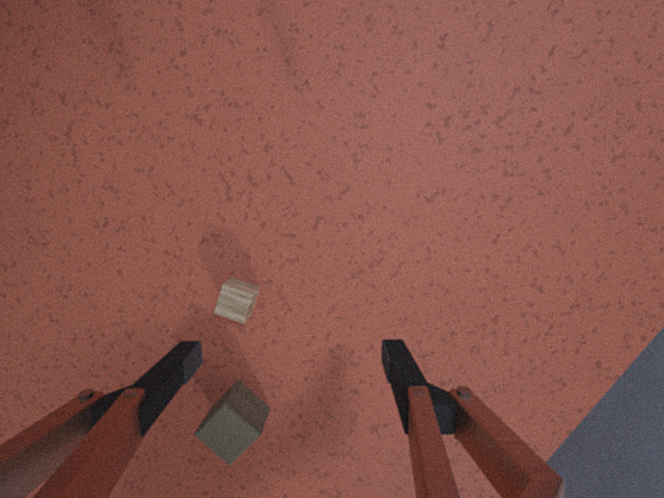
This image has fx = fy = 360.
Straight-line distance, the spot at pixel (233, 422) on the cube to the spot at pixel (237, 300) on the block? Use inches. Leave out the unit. 3
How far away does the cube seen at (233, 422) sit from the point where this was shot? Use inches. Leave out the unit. 8.9
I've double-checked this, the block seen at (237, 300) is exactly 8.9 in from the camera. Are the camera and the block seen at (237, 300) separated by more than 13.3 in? no
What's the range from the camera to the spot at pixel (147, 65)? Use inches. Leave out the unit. 9
